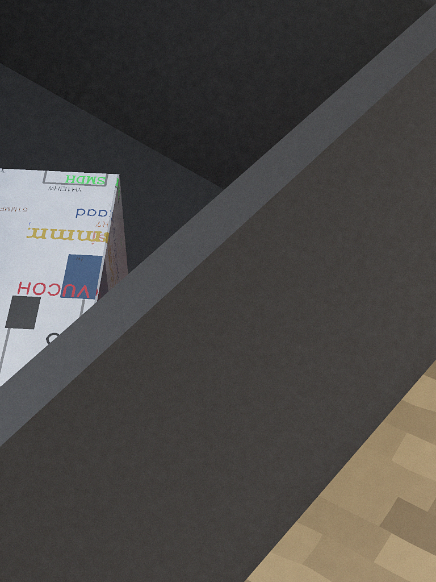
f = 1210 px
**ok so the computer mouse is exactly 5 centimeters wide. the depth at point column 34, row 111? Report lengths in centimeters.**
70 centimeters

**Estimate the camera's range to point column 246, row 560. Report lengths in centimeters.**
49 centimeters

